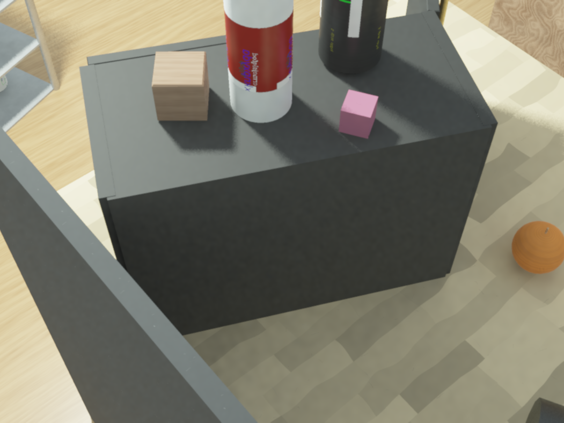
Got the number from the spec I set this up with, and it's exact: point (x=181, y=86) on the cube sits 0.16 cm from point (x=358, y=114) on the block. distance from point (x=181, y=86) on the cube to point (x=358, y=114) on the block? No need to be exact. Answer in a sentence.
Roughly 0.16 meters. The 0.16 cm figure must have the wrong number or unit.
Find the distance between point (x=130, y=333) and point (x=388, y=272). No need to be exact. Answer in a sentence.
I get 0.36 meters.
